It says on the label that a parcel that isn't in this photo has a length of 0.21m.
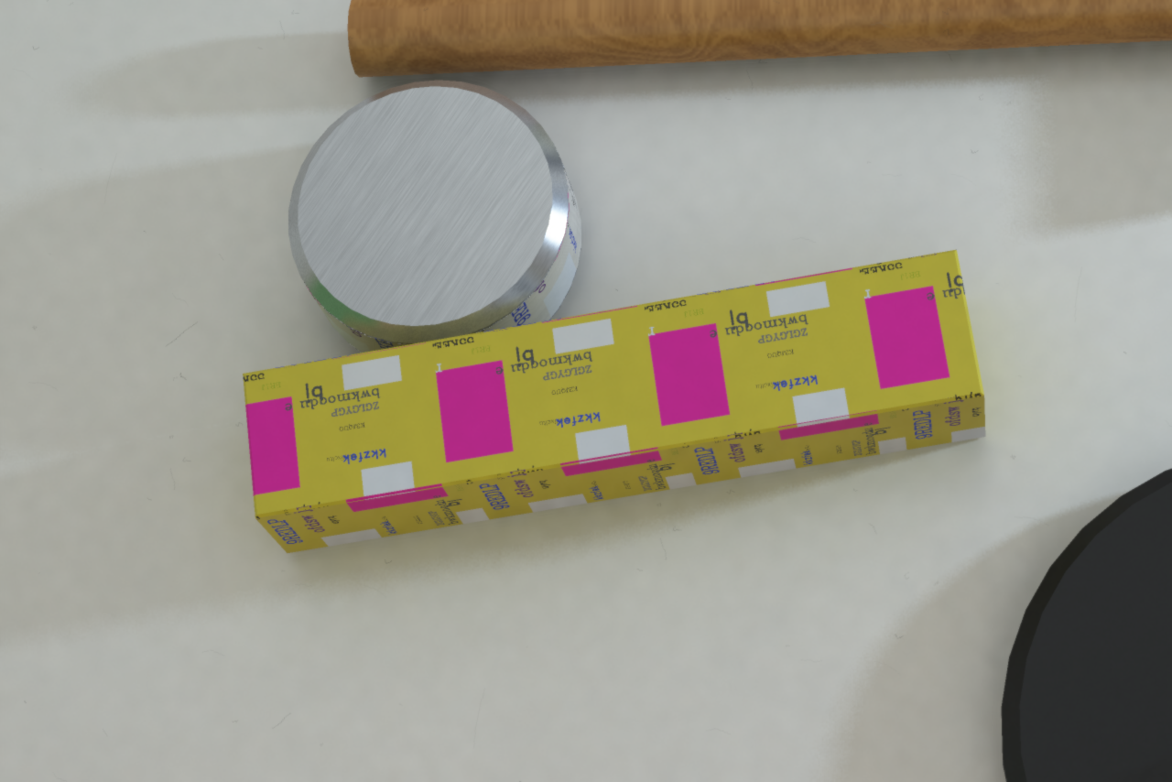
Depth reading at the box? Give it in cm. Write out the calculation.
Physical size ≈ 20.9 cm
Edges: (251, 468), (973, 342)
Apparent size = √((973 − 251)² + (468 − 342)²) = 733 px
Focal length ≈ 2710 px
Distance = focal length × physical size ÷ apparent size = 2710 × 20.9 ÷ 733 = 77.3 cm
